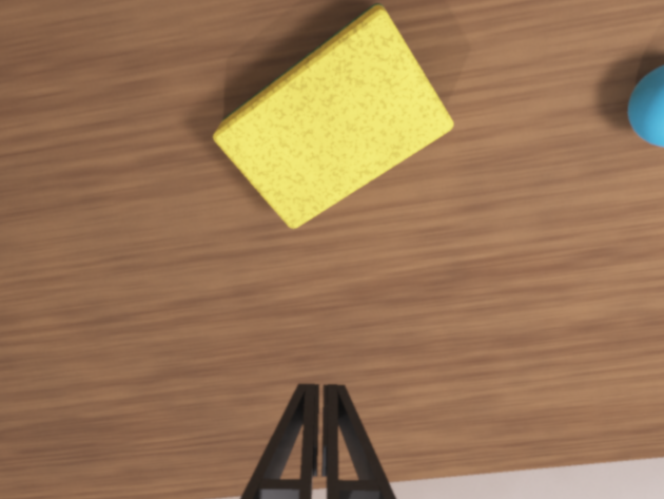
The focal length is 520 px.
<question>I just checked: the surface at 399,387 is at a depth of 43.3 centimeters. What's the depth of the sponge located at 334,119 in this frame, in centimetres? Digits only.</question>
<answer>28.5</answer>
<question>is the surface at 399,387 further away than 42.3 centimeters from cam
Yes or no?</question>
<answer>yes</answer>
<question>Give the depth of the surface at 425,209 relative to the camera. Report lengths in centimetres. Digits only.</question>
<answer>34.6</answer>
